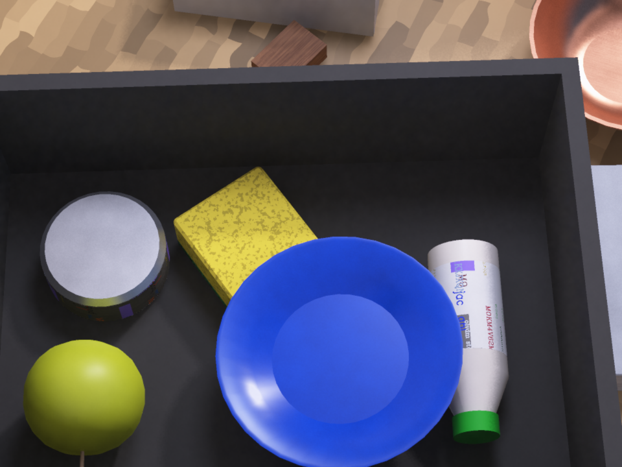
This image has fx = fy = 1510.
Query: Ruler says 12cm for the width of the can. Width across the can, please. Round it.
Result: 12cm.
